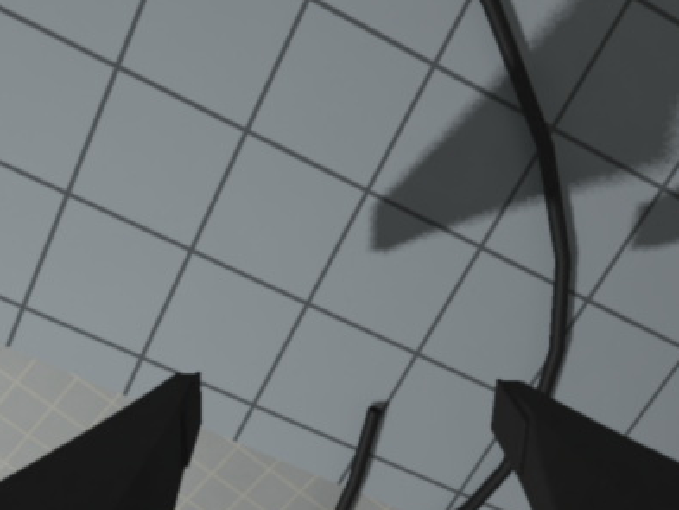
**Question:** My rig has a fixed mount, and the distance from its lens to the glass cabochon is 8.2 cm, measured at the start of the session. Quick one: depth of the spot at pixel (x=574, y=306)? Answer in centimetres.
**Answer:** 19.2 cm

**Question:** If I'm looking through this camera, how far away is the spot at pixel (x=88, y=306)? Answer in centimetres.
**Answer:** 17.7 cm

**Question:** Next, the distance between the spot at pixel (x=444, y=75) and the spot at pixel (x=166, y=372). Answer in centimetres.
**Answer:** 11.9 cm

